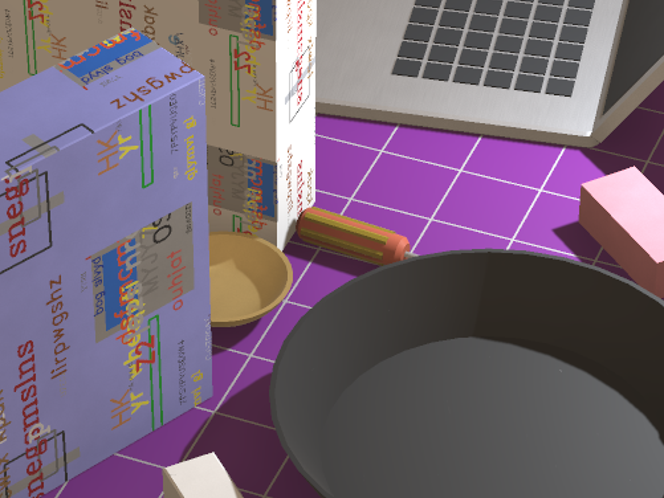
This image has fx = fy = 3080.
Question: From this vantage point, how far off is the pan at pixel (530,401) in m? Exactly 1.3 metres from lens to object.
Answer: 1.3 metres from the camera.

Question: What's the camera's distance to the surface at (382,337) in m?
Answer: The depth is 1.3 metres.

